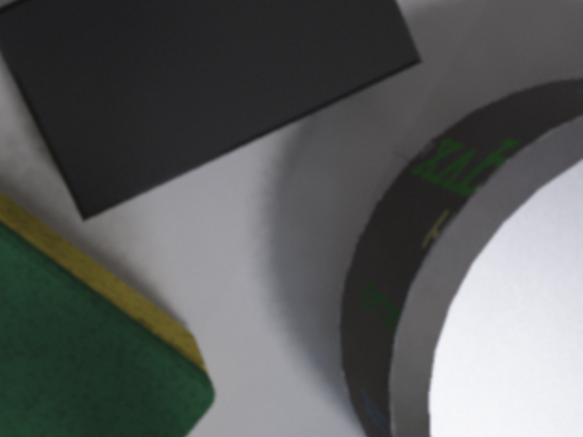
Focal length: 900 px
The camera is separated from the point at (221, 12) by 134 millimeters.
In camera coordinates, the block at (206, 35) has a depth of 135 millimeters.
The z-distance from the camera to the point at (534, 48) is 166 millimeters.
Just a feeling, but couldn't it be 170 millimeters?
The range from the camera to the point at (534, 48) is 166 millimeters.
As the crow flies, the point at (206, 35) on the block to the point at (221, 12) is 4 millimeters.
